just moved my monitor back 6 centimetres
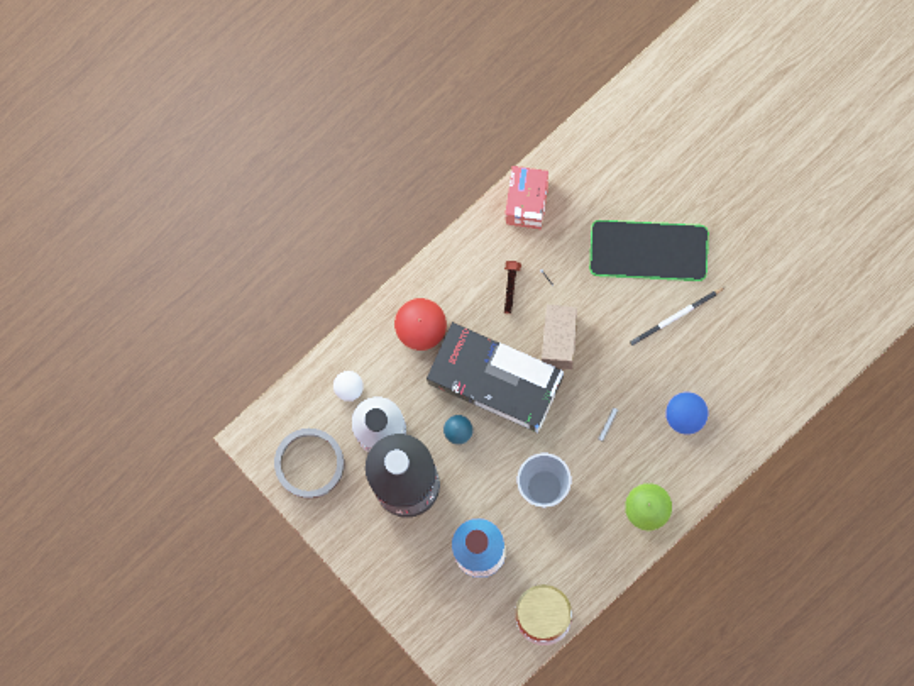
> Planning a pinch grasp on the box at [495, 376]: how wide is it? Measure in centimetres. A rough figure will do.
Maybe 9 centimetres.
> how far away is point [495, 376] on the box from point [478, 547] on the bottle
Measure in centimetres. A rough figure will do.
Estimated: 27 centimetres.
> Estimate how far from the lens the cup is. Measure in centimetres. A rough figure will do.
487 centimetres, roughly.
